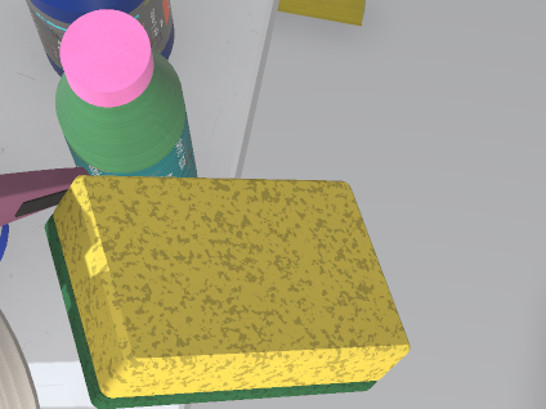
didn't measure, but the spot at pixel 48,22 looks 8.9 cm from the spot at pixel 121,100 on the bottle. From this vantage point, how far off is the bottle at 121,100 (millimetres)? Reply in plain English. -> About 529 mm.
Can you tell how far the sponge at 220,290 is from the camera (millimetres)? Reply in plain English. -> Approximately 450 mm.
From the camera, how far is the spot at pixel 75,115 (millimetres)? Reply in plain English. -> Roughly 549 mm.
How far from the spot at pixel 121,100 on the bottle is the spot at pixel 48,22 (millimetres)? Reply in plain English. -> They're about 101 mm apart.
